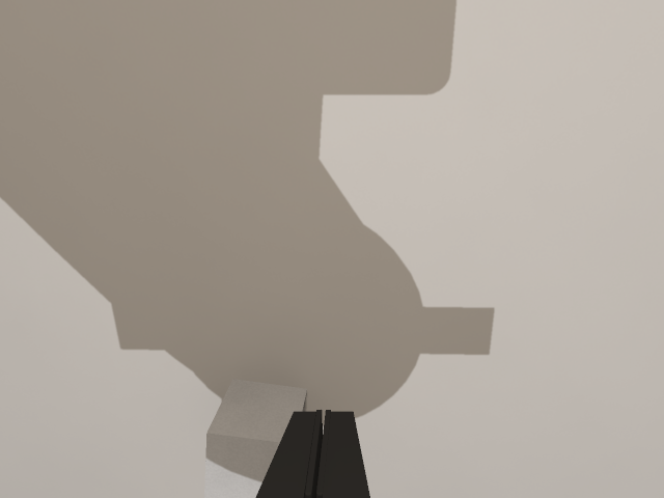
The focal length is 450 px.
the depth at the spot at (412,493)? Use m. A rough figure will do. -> 0.18 m
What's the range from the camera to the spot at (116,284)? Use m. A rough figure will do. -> 0.16 m
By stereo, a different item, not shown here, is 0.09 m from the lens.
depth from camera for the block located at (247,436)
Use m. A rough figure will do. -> 0.15 m
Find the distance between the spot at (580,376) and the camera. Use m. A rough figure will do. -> 0.16 m
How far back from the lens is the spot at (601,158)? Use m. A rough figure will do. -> 0.13 m
